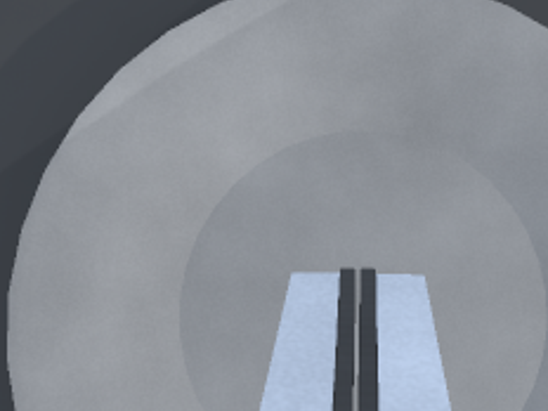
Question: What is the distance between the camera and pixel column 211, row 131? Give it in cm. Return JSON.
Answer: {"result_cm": 20.1}

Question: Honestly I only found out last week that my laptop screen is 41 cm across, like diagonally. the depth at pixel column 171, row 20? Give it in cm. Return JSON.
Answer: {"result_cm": 21.4}

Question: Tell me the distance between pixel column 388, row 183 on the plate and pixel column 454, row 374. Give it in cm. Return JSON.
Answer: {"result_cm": 5.7}

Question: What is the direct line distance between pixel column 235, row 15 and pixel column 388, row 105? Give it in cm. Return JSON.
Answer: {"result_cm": 4.9}

